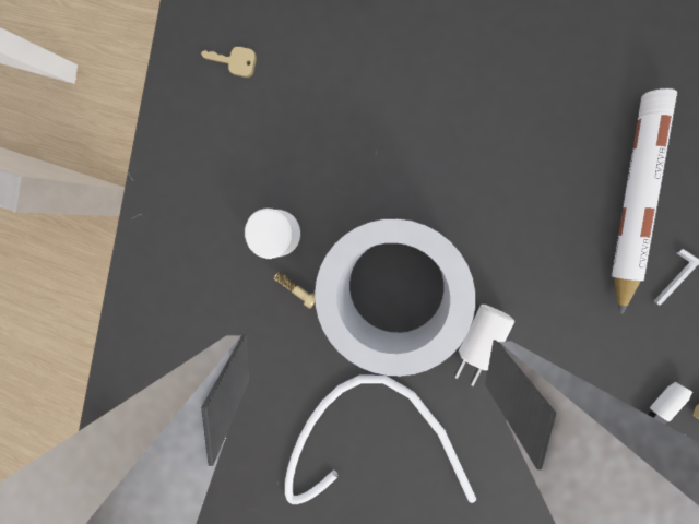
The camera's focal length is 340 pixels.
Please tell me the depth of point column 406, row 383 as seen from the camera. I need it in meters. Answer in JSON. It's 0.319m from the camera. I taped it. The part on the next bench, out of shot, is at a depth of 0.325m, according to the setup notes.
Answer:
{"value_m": 0.319}
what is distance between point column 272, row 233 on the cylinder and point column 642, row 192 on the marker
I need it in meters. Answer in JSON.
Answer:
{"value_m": 0.29}
